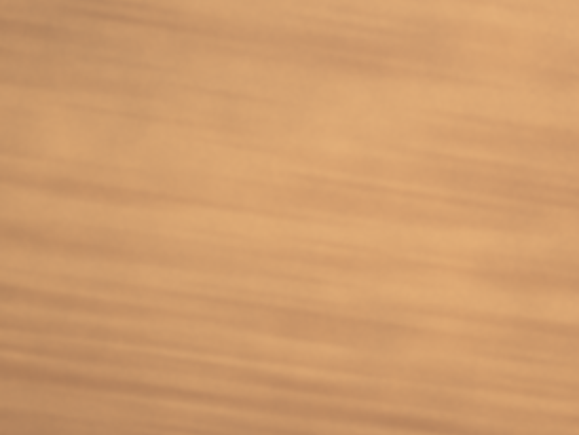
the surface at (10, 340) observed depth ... 17 centimeters.
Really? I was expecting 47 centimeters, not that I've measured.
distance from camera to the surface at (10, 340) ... 17 centimeters.
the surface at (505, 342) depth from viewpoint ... 17 centimeters.
